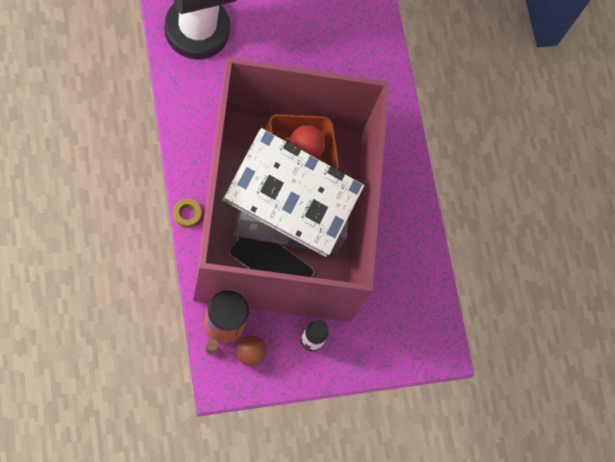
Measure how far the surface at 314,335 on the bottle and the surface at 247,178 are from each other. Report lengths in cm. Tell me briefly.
Approximately 31cm.
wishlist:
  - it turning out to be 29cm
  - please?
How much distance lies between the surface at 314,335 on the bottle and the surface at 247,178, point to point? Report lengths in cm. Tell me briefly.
Straight line: 31cm.
